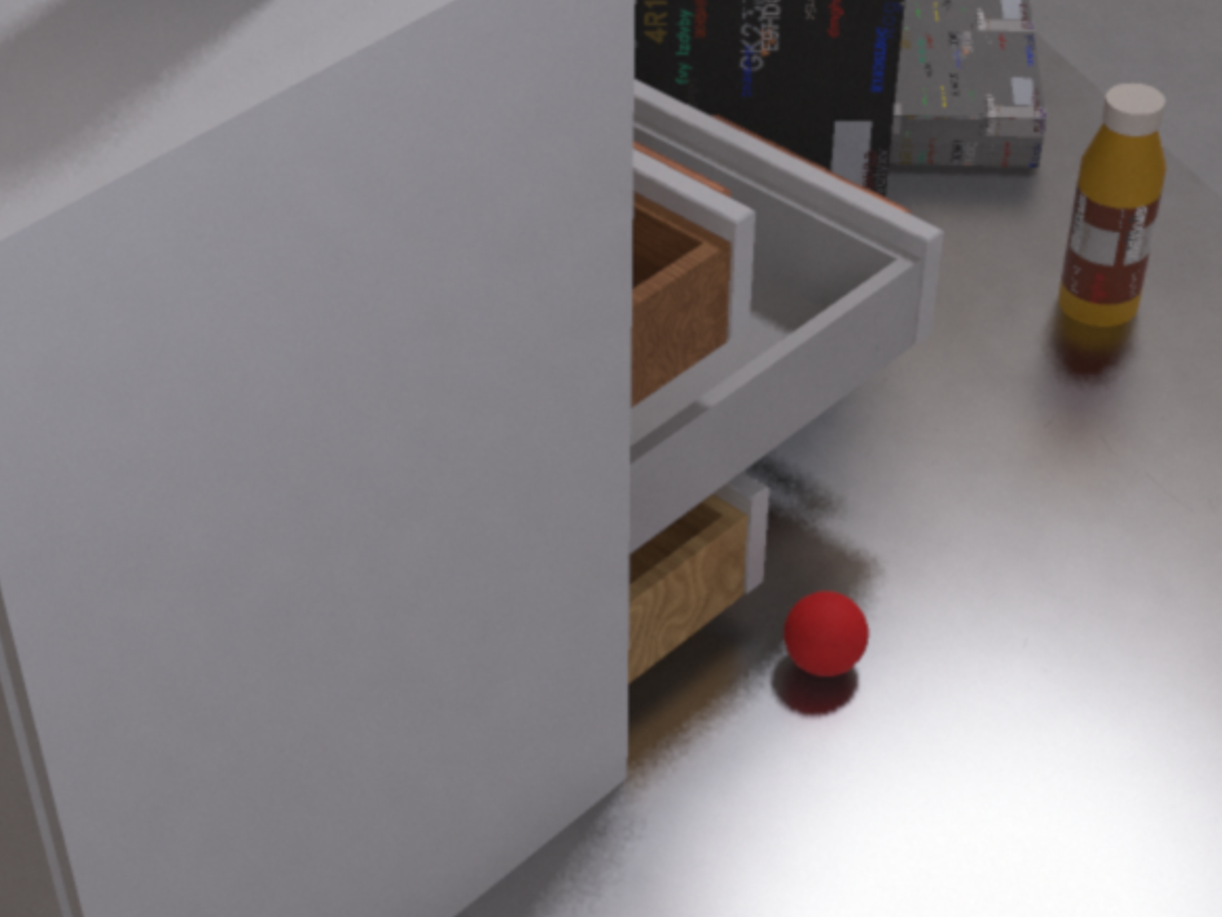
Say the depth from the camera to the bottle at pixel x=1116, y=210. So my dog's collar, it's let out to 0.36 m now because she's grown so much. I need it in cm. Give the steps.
Physical size ≈ 13.7 cm
Edges: (1094, 325), (1138, 84)
Apparent size = √((1138 − 1094)² + (325 − 84)²) = 245 px
Focal length ≈ 2290 px
Depth = focal length × physical size ÷ apparent size = 2290 × 13.7 ÷ 245 = 128.1 cm
